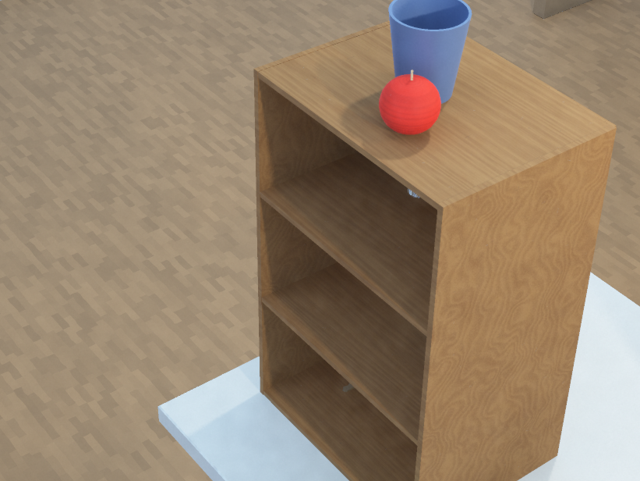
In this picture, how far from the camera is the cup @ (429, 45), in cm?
125 cm
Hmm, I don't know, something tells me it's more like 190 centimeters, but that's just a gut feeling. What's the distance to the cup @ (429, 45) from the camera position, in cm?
125 cm
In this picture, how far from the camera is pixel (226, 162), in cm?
323 cm
